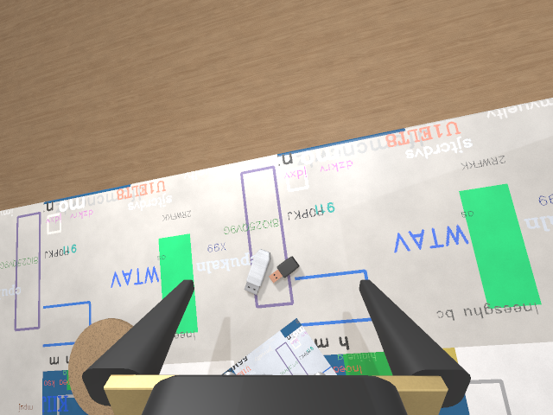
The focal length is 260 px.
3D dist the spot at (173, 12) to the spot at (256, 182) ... 1735 millimetres
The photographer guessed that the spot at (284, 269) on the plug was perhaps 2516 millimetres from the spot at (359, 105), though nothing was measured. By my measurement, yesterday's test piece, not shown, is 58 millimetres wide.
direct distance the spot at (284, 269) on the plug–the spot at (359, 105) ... 1158 millimetres
